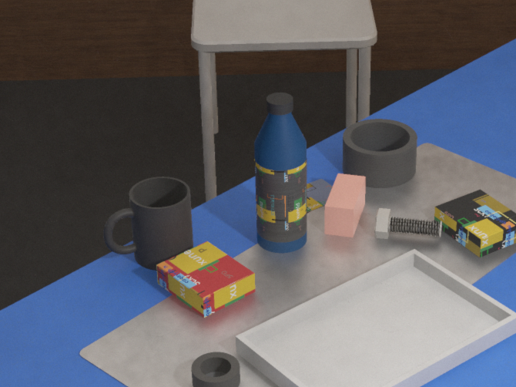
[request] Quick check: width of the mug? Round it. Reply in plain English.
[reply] 0.1 meters
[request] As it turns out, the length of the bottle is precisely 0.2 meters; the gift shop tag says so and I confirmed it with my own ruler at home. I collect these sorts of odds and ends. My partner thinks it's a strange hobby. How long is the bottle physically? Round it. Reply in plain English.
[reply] It's 0.2 meters.
